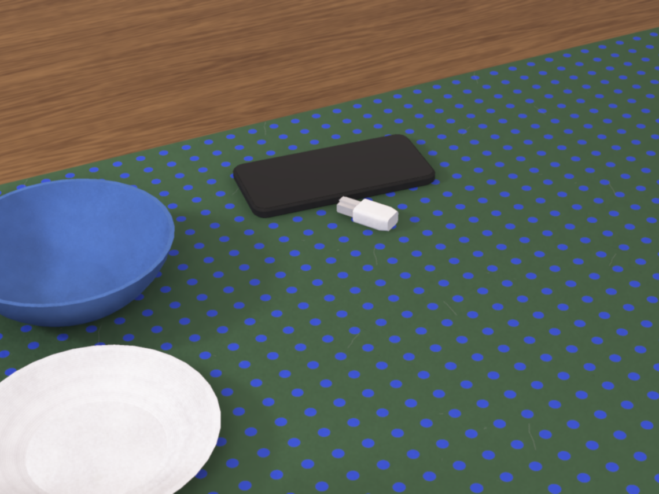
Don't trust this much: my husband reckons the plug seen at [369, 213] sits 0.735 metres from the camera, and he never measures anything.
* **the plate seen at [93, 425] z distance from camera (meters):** 0.704
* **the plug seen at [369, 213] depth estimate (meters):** 0.866
